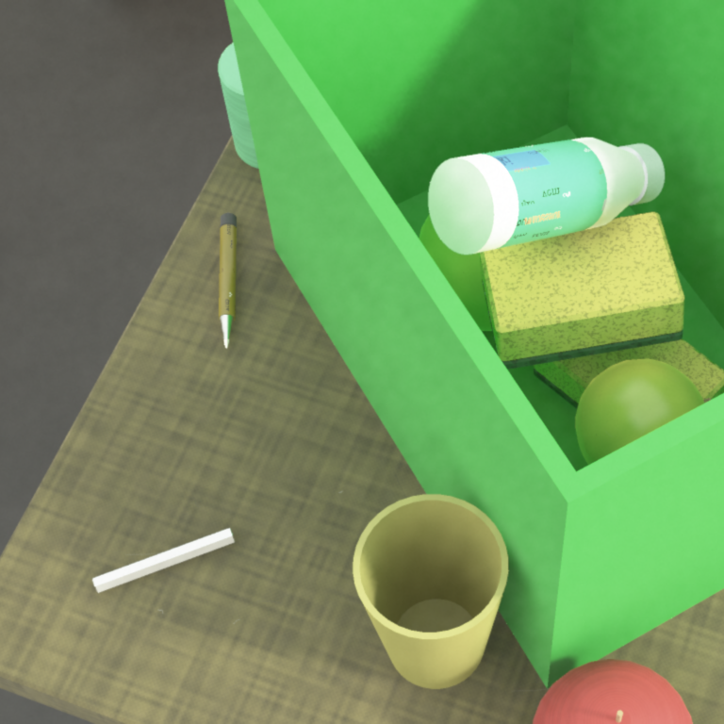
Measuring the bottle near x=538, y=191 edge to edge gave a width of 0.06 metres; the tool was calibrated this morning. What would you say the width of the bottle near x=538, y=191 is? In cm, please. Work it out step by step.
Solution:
Physical size = 6.0 cm (your figure)
So the width is 6.0 cm.
